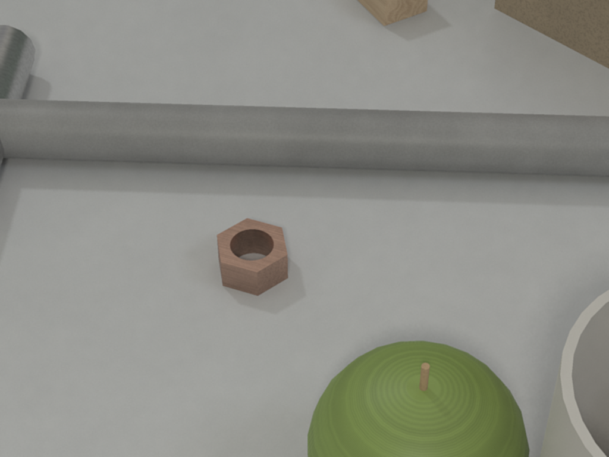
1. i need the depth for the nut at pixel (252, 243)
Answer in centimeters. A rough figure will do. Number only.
51
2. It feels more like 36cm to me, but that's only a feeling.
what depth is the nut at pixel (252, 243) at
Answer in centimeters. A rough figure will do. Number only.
51
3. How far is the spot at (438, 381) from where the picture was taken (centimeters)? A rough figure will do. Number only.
39
